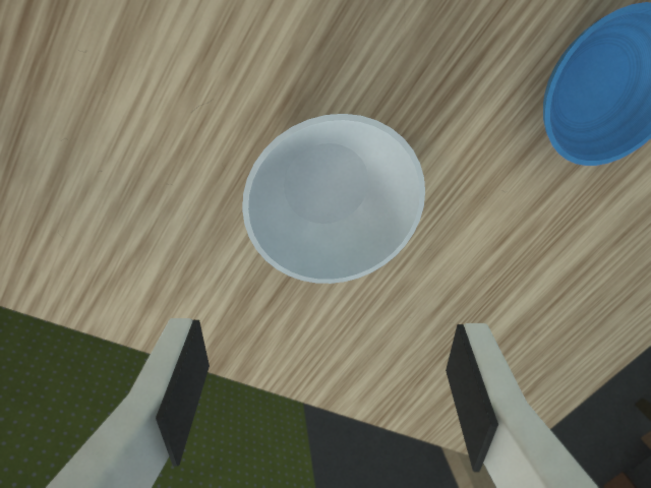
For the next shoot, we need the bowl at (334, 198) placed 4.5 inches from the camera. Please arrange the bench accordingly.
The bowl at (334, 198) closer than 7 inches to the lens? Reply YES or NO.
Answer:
NO
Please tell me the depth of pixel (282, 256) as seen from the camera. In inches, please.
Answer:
9.6
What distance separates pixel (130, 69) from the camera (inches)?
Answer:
8.2
